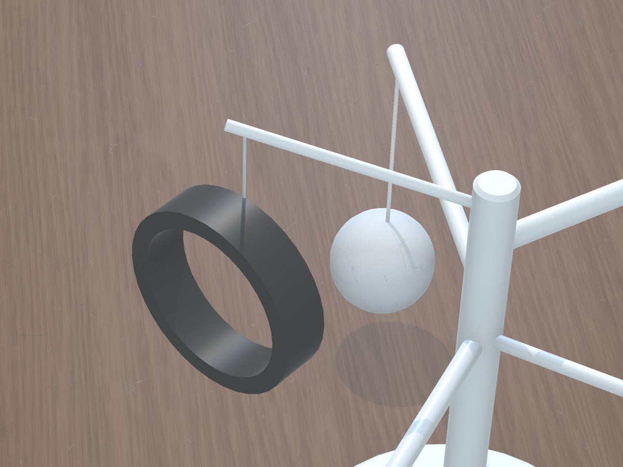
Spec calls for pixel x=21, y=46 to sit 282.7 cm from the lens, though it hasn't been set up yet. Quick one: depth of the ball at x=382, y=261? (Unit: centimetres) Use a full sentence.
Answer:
Measured from the camera, the ball at x=382, y=261 is 113.2 cm away.
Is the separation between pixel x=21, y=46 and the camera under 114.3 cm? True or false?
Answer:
False
